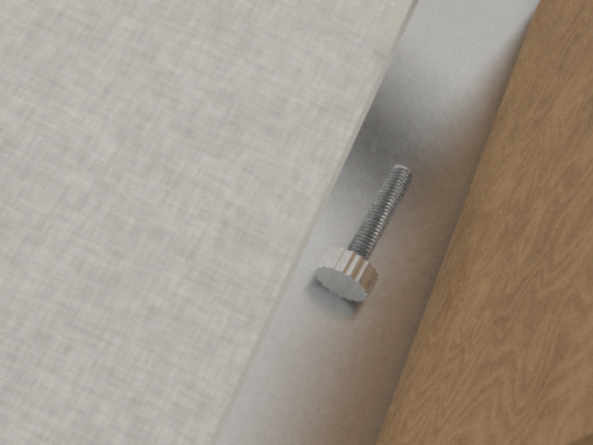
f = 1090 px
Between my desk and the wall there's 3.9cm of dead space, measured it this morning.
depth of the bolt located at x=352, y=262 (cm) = 34
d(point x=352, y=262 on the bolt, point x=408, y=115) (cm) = 7
